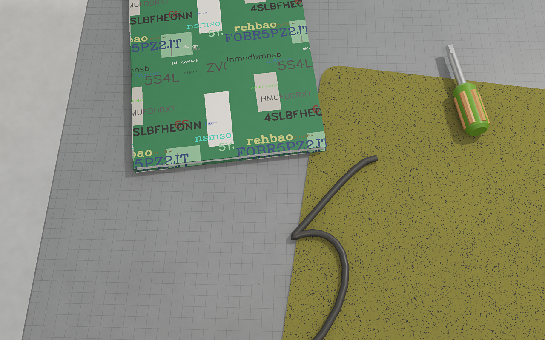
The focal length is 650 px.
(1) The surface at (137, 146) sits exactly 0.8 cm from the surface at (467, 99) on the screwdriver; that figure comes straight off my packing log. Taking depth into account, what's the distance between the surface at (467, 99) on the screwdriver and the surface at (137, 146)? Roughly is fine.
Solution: 0.8 cm can't be right. It looks like about 30 cm.
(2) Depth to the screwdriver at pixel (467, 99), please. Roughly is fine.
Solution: 58 cm.
